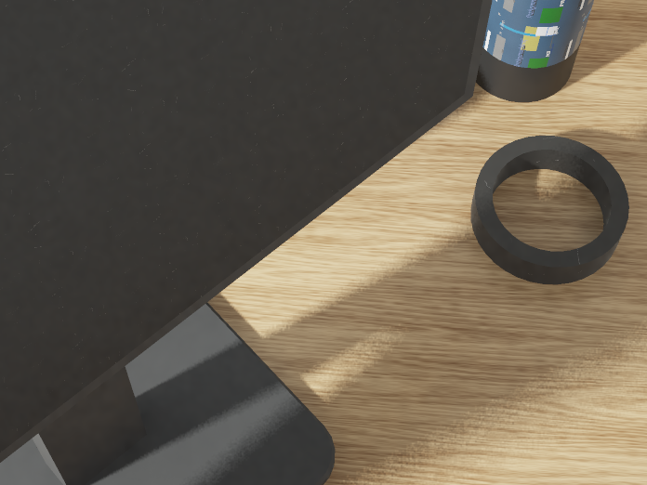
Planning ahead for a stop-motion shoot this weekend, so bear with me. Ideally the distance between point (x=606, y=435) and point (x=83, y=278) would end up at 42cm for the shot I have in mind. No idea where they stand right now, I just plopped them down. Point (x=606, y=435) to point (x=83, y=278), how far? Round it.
37cm

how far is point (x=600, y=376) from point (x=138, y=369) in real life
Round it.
28cm

